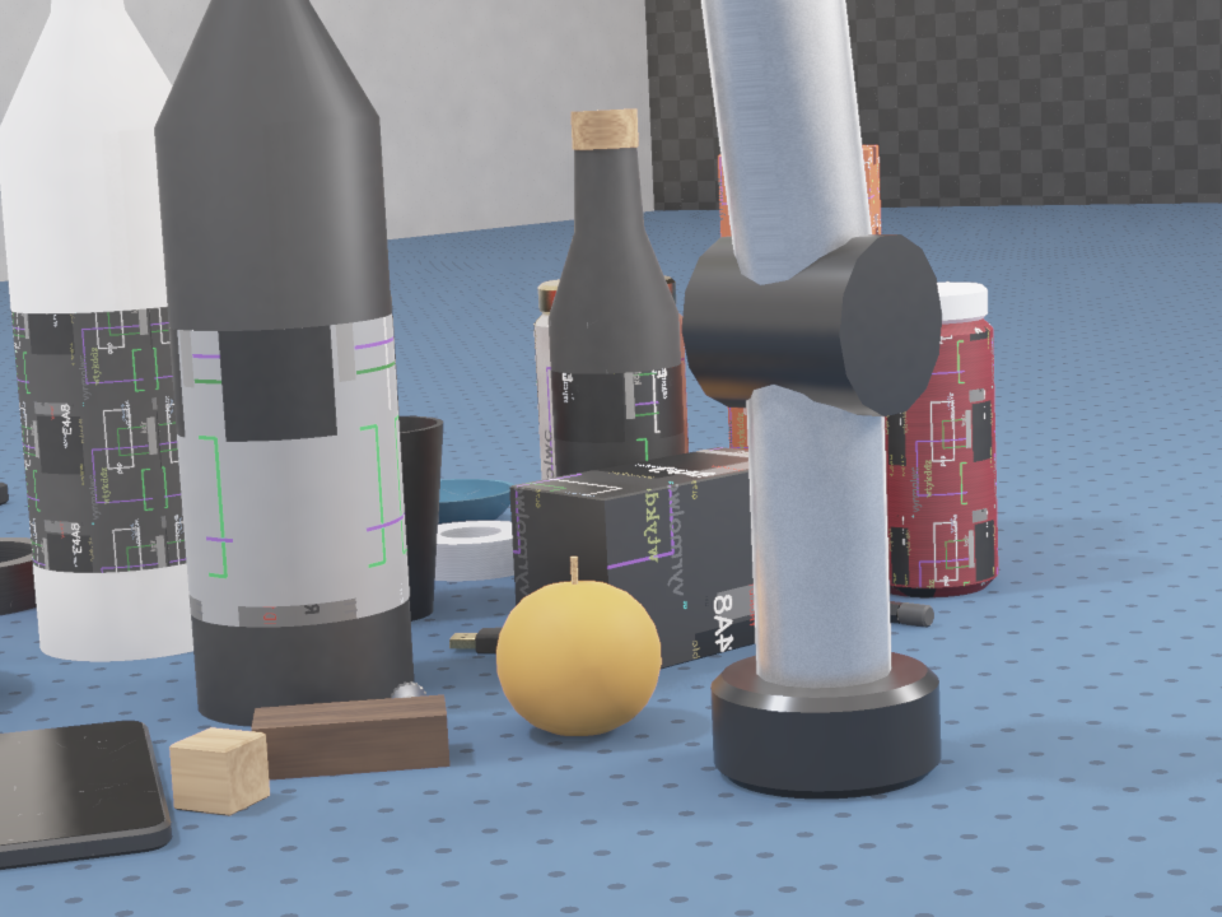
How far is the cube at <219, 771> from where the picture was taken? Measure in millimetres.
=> 781 mm
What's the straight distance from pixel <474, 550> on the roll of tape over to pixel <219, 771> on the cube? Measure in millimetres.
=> 387 mm
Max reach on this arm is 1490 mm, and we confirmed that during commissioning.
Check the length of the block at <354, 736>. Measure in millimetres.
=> 65 mm
